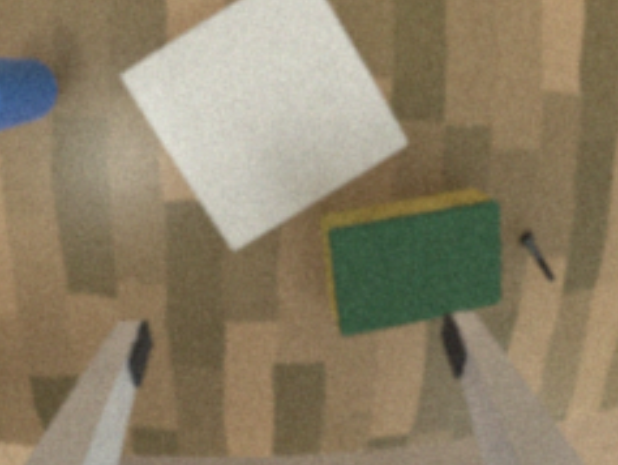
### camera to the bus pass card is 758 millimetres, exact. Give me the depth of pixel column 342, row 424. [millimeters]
approximately 322 millimetres

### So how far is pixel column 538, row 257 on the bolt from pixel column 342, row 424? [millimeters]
approximately 150 millimetres

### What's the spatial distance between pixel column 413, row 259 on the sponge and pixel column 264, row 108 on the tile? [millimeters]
approximately 100 millimetres

